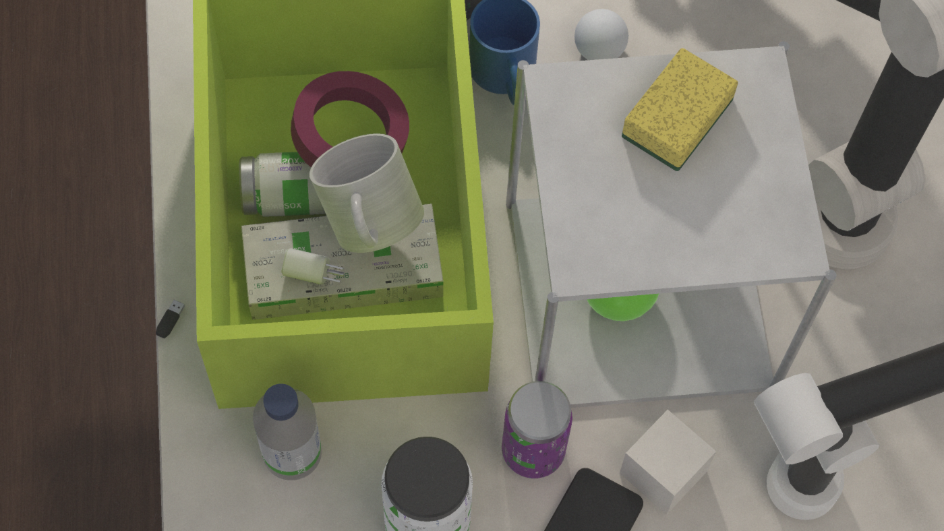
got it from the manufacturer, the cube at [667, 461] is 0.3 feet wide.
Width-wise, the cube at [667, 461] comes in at 0.3 feet.
